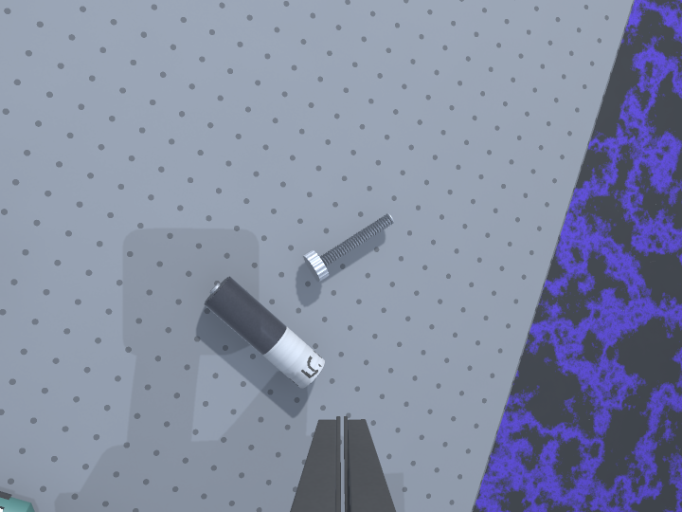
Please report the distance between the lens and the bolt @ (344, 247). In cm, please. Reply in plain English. Along the camera's viewing axis, the bolt @ (344, 247) is 24.5 centimeters out.
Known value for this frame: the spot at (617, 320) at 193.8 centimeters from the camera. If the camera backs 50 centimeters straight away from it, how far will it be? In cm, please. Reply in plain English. That would be 243.8 centimeters.
